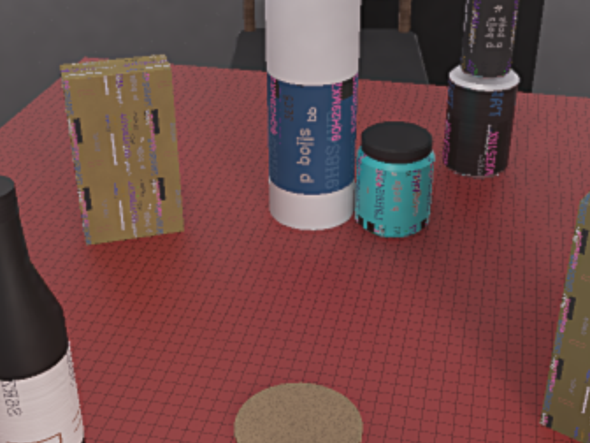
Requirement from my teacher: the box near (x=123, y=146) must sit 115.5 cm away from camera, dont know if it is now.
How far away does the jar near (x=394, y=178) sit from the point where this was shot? 86.8 cm
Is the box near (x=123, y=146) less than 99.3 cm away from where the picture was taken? yes
